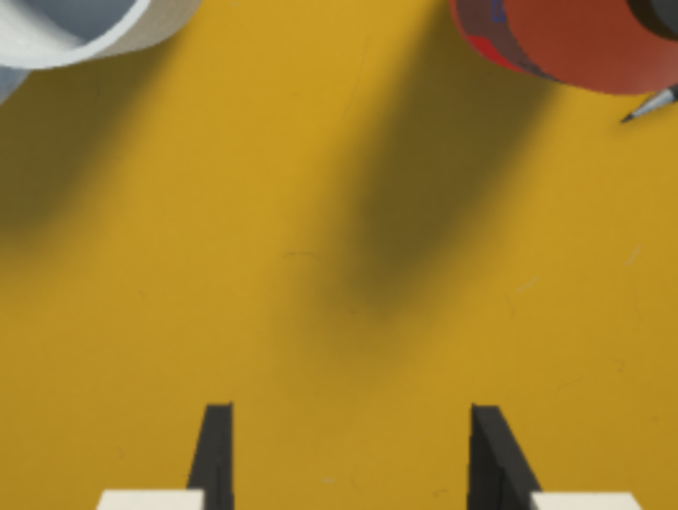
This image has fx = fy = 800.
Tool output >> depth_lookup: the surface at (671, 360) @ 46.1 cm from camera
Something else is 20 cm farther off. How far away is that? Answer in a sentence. That comes to 66.1 cm.
